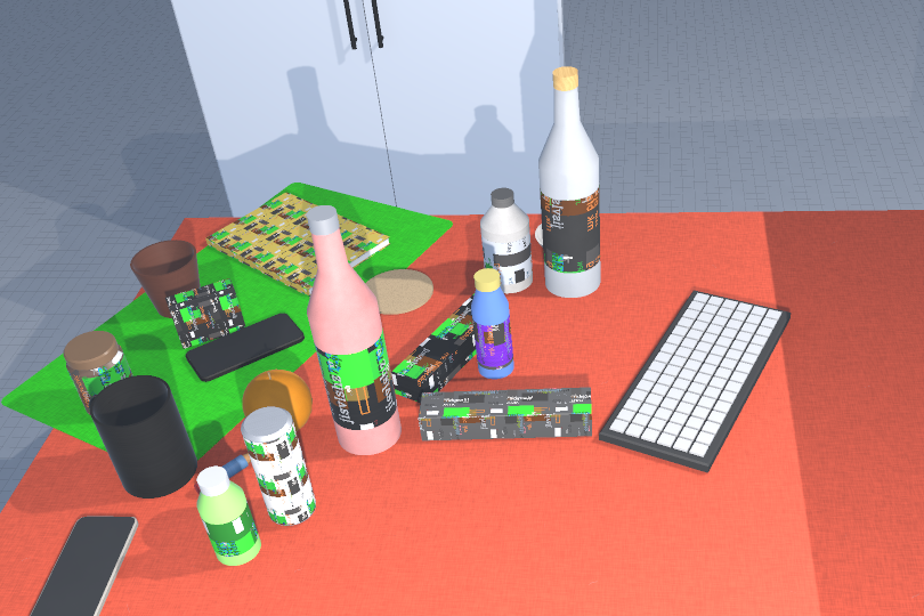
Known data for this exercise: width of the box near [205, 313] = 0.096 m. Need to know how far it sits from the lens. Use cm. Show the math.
Actual span = 9.6 cm (from the question)
Endpoints: (175, 323), (237, 303)
Apparent span = sqrt((237 - 175)^2 + (323 - 303)^2) = 65 px
Focal length ≈ 1040 px
Depth = focal length * actual span / apparent span = 1040 * 9.6 / 65 = 153.6 cm
